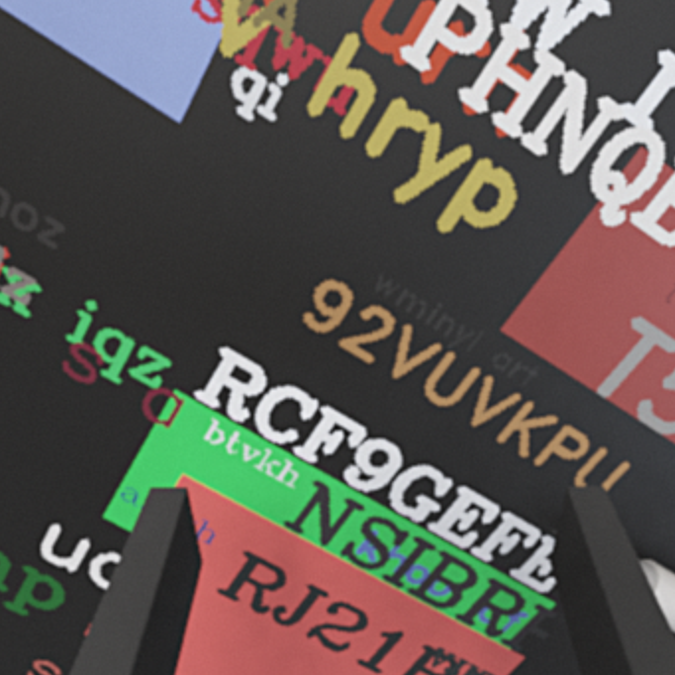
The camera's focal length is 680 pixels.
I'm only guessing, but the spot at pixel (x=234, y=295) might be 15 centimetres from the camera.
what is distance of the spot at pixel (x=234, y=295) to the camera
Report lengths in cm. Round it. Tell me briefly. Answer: Along the camera's viewing axis, the spot at pixel (x=234, y=295) is 17 centimetres out.
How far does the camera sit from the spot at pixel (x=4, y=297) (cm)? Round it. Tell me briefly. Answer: The distance from the camera to the spot at pixel (x=4, y=297) is 18 centimetres.
